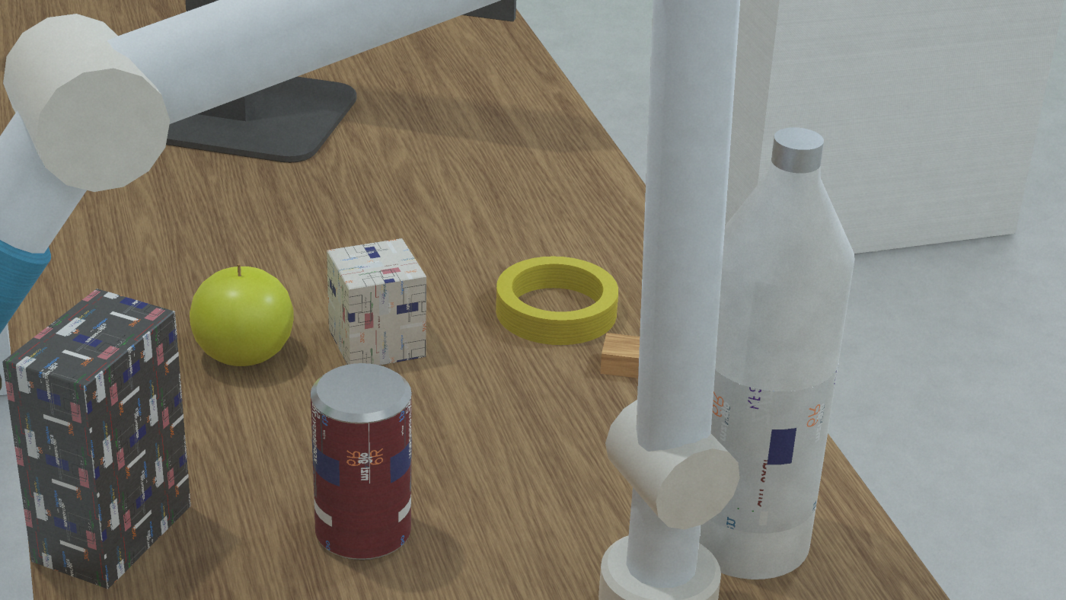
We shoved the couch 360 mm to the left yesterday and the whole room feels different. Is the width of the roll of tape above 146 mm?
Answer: No
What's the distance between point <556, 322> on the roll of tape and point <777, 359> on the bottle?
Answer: 346 mm
